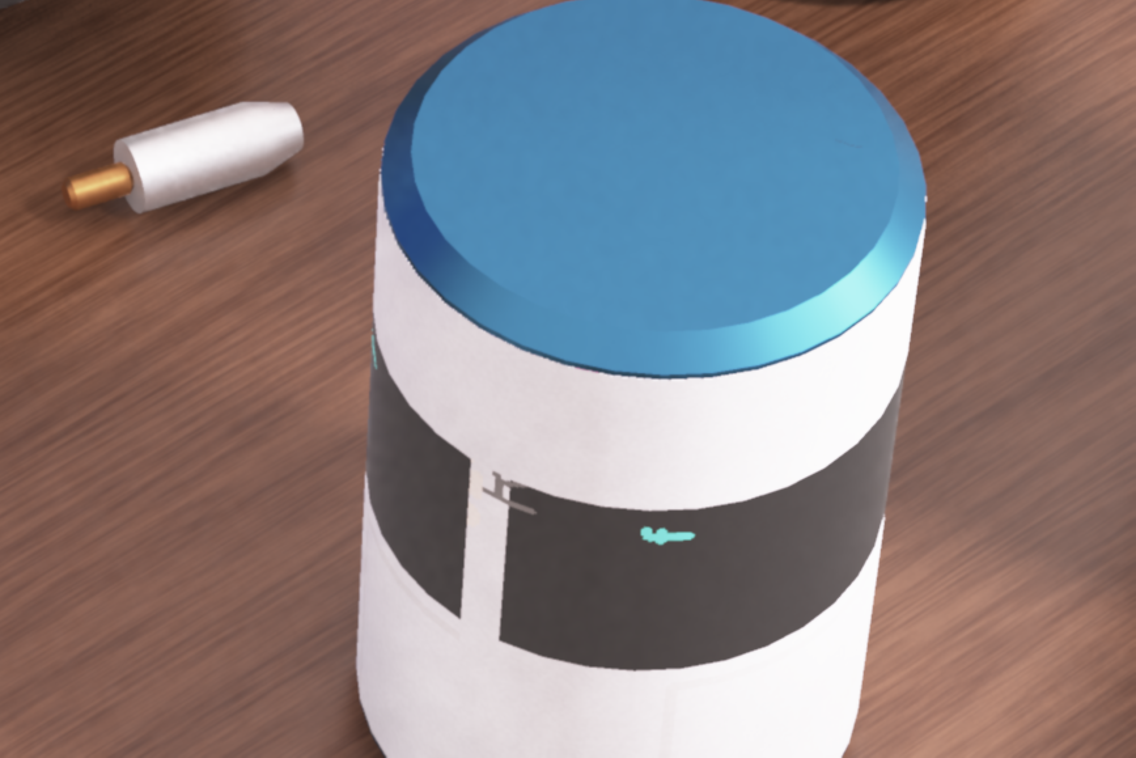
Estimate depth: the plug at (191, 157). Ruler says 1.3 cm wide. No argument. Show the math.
Real span = 1.3 cm (given)
Edges: (171, 125), (192, 196)
Span in pixels = √((192 − 171)² + (196 − 125)²) = 74 px
Focal length ≈ 5760 px
Depth = focal length × real span / span in pixels = 5760 × 1.3 / 74 = 101.2 cm
